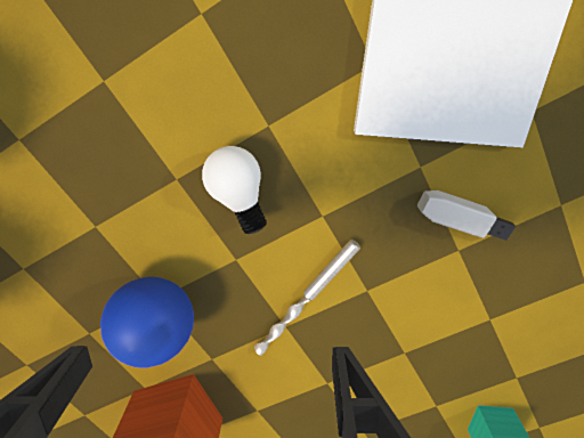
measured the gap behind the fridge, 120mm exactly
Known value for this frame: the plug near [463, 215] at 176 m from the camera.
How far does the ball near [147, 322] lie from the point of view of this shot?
174mm
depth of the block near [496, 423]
235mm
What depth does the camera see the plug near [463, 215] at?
It looks closer to 176mm, so I'd double-check that 176 m.
